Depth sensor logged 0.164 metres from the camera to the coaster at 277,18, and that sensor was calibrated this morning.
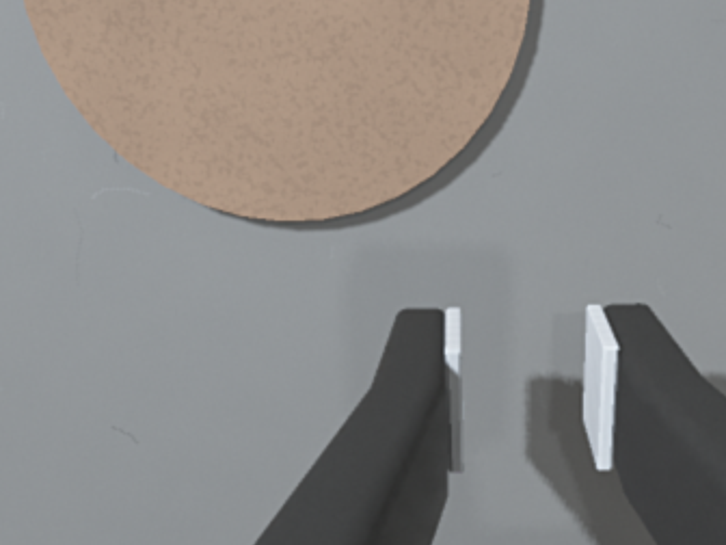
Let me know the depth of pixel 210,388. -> 0.203 metres
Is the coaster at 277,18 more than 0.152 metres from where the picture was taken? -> yes
